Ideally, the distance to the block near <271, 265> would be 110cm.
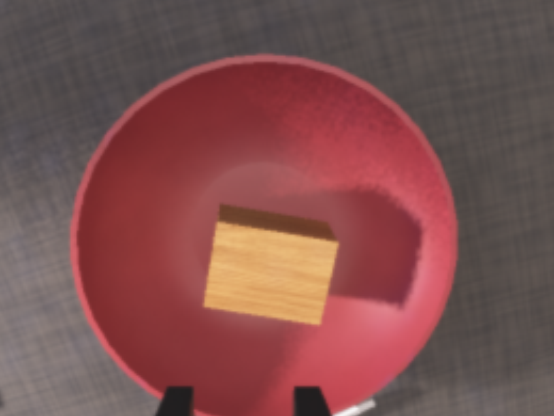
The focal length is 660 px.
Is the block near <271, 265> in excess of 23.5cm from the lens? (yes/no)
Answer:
Yes.
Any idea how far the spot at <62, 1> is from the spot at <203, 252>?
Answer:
14.3cm.
